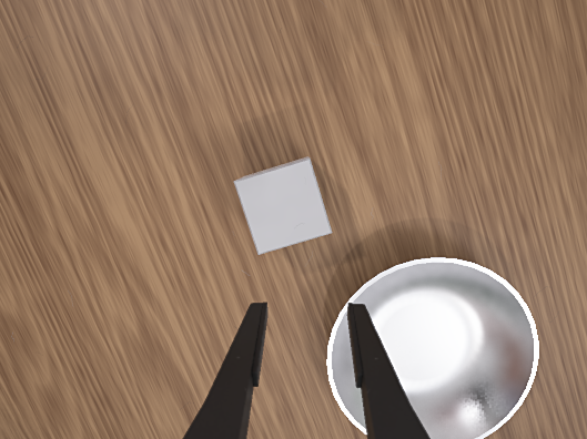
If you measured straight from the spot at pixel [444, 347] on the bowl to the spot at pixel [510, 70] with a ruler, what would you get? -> approximately 7.8 inches
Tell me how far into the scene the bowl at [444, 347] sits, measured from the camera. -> approximately 11 inches
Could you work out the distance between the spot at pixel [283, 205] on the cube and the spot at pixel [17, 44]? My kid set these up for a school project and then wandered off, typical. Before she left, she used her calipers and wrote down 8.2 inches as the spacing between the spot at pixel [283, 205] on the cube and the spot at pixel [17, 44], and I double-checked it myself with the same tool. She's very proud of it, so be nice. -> 8.2 inches
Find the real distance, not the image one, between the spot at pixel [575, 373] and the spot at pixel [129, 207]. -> approximately 13.9 inches
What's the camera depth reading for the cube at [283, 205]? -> approximately 8.7 inches
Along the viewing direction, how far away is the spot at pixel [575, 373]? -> approximately 11.3 inches
